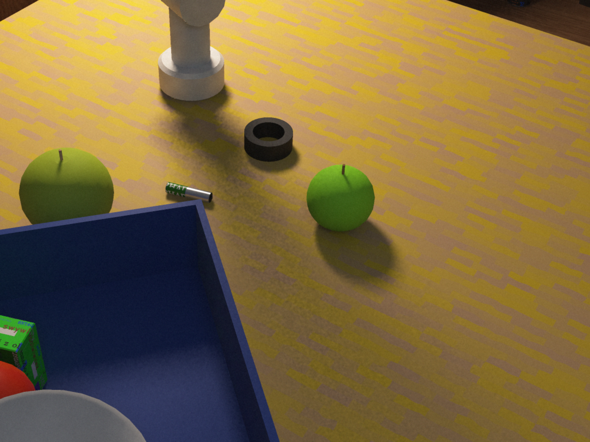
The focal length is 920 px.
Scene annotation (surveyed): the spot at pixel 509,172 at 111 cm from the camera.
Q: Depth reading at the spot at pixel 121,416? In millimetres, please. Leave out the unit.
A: 725
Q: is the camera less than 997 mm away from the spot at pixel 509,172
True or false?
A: False.
